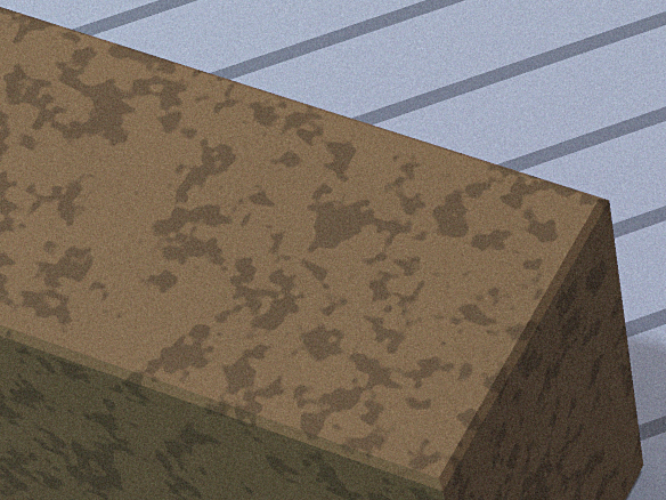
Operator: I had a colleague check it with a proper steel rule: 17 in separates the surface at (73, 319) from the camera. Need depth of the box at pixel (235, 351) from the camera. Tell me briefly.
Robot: The depth is 16.8 in.
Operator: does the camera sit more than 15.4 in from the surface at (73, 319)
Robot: yes
